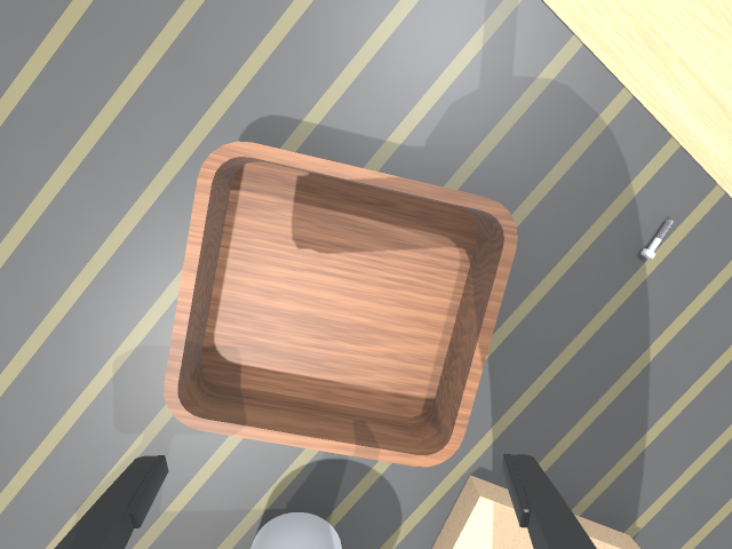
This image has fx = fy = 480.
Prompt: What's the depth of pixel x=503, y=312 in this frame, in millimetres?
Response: 300

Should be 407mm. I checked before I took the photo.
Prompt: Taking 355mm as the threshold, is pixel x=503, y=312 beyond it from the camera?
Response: yes

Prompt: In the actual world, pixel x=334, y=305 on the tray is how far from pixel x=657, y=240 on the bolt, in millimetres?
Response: 274

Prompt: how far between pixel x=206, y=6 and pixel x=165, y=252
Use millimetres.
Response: 186

